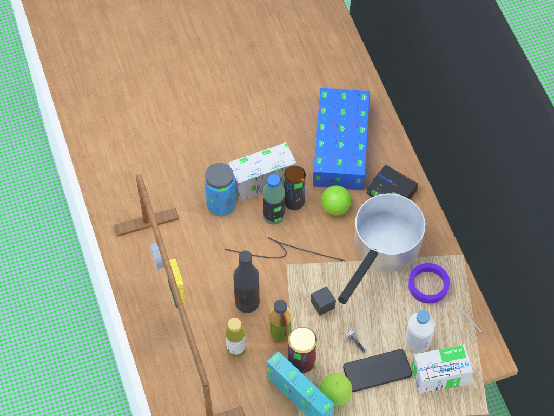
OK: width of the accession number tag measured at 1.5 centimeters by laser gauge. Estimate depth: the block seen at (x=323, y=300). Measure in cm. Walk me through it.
Physical span ~ 5.2 cm
Edges: (313, 305), (332, 296)
Span in the image = sqrt((332 - 313)**2 + (305 - 296)**2) = 21 px
Focal length ~ 1320 px
Depth = focal length * physical span / span in the image = 1320 * 5.2 / 21 = 326.9 cm
